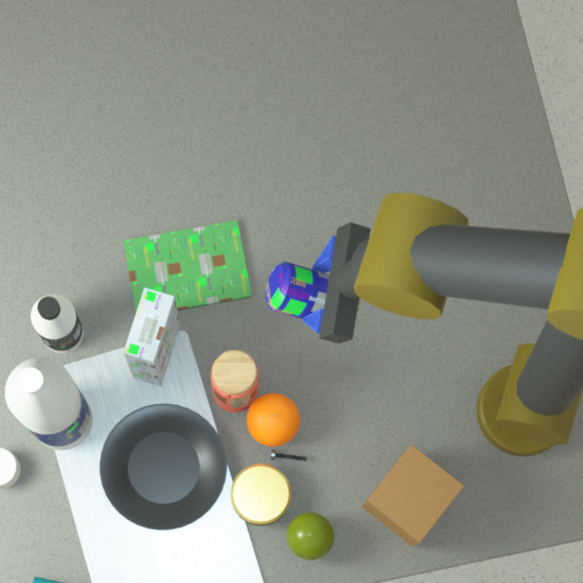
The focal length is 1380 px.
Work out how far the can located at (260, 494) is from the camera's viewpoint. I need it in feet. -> 6.3 ft
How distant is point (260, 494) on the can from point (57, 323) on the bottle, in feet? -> 1.2 ft
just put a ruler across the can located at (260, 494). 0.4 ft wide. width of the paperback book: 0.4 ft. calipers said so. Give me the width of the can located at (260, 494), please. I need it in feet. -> 0.4 ft
